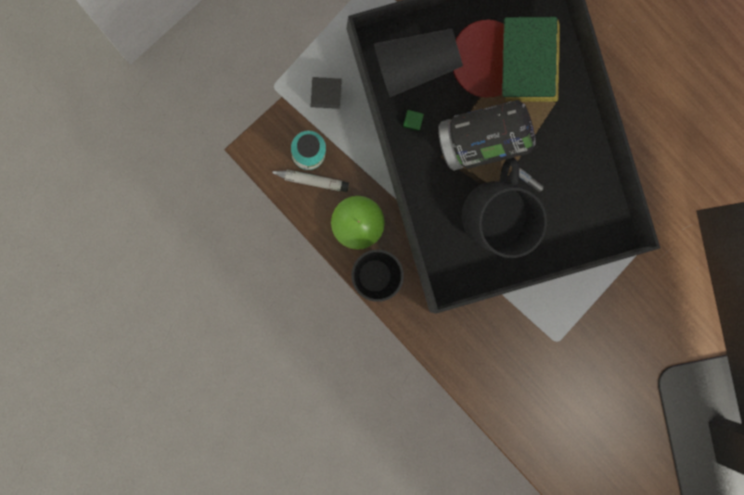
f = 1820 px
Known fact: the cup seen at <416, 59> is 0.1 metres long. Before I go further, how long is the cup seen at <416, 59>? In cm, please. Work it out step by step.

Real span ≈ 10.0 cm, as given
There's nothing to calculate: the length is 10.0 cm.
